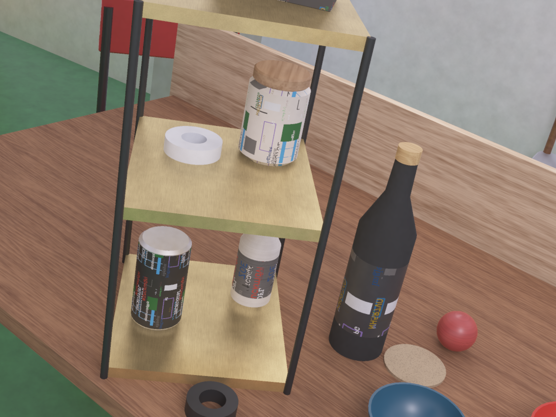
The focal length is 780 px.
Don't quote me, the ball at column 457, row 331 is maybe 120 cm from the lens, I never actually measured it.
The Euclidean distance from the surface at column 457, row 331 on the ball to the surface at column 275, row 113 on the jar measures 40 cm.
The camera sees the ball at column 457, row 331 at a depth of 108 cm.
